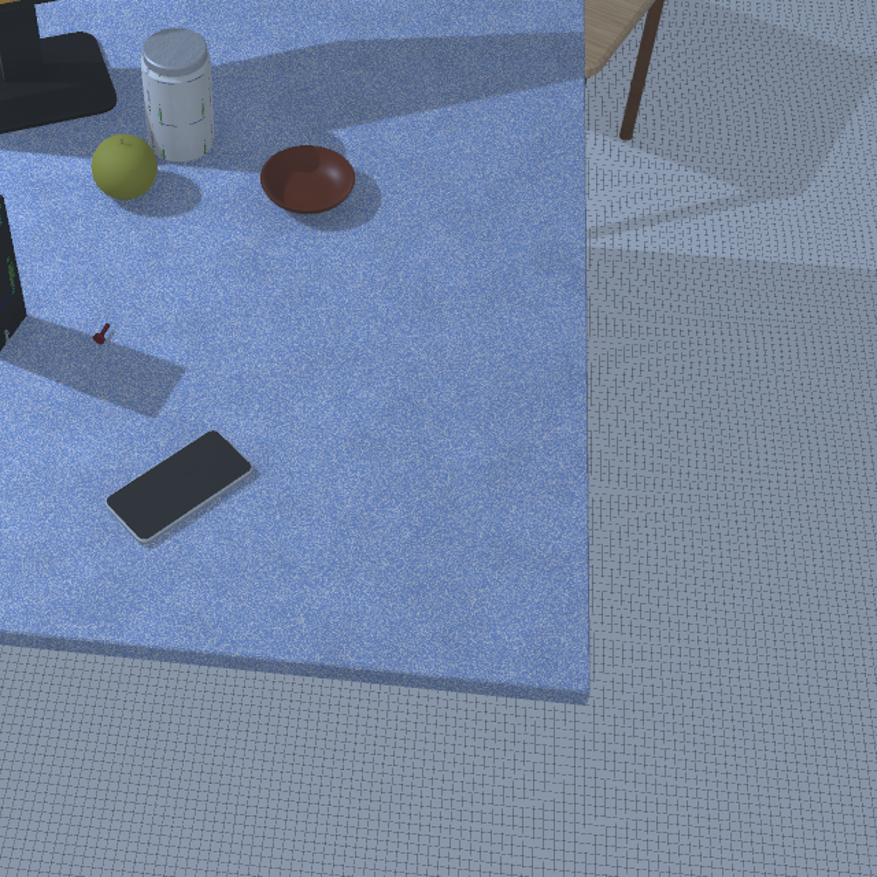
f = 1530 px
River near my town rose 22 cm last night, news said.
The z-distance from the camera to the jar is 187 cm.
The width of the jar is 8 cm.
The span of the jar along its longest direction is 16 cm.
